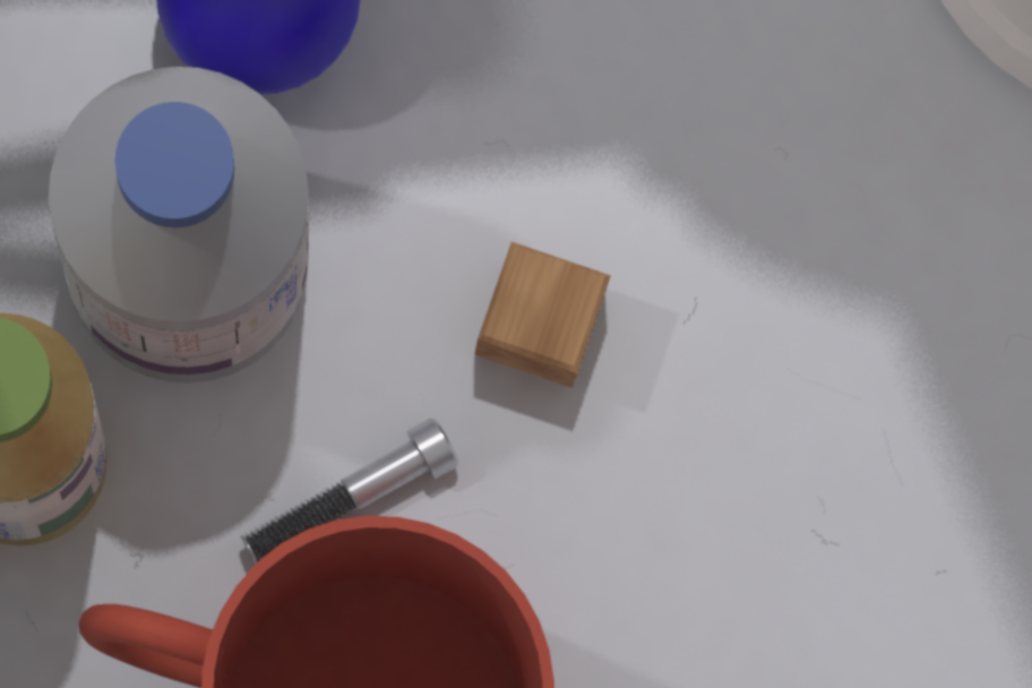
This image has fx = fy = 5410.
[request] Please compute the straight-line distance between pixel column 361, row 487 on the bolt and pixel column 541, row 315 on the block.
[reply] 0.07 m
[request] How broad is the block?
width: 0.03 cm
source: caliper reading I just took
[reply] 0.03 cm can't be right. It looks like about 0.03 m.
